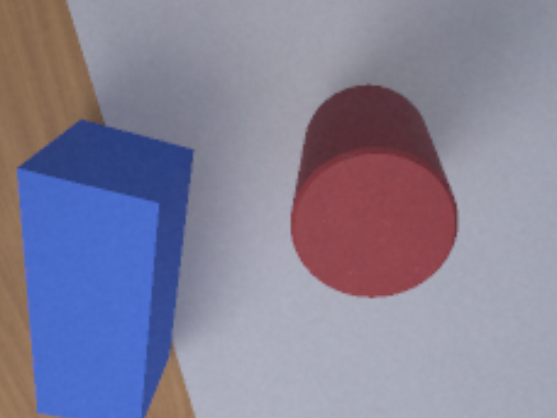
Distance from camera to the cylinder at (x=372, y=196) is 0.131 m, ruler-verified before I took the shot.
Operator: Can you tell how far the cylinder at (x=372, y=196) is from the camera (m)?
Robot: 0.131
